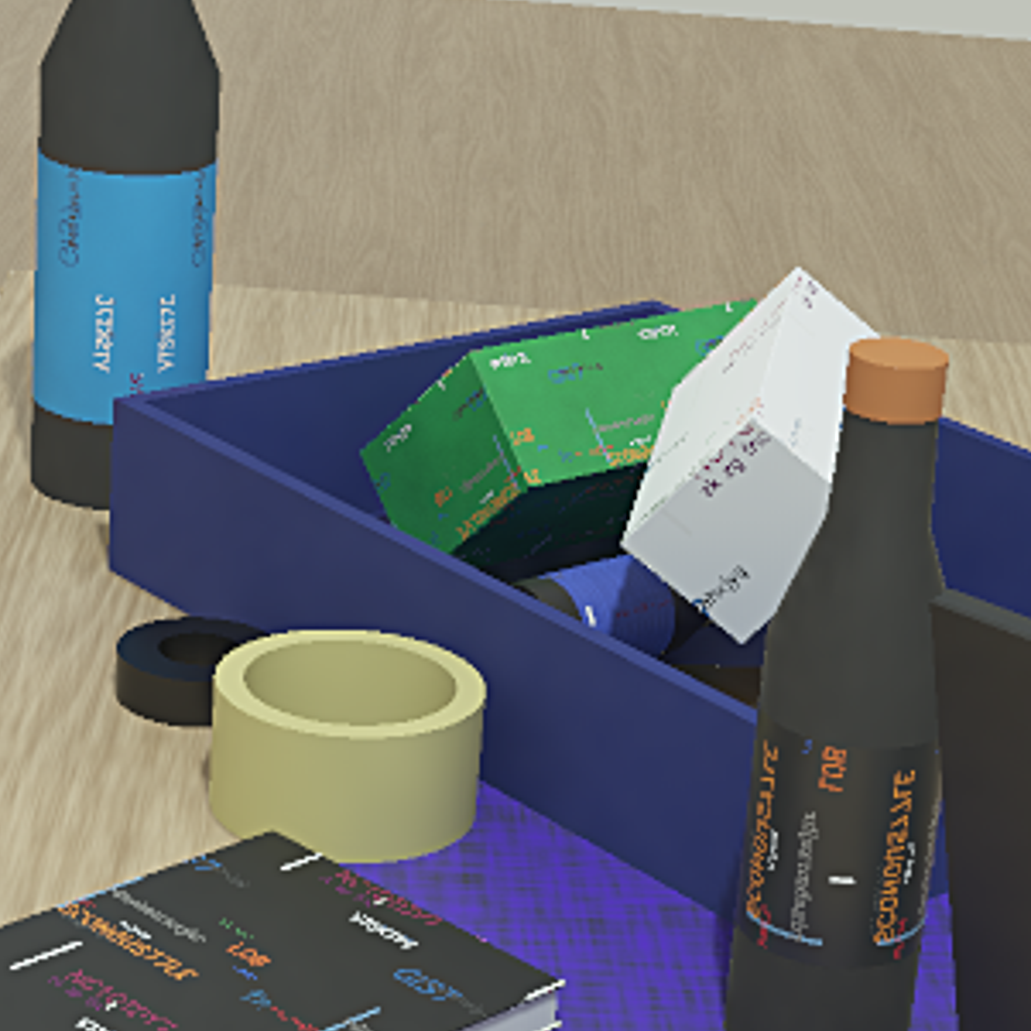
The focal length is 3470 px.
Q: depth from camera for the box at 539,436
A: 1.392 m
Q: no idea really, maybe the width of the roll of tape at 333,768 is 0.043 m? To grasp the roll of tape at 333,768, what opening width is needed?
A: 0.092 m
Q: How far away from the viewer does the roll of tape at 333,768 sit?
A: 1.192 m
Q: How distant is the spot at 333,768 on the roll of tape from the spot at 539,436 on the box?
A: 0.245 m
